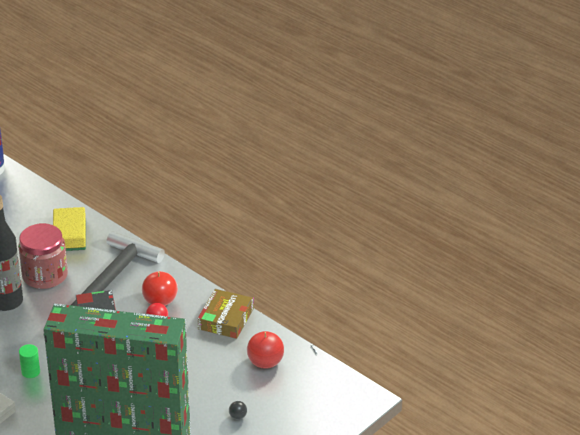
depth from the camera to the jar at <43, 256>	3.06 metres
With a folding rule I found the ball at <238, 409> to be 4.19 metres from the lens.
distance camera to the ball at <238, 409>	4.19 metres
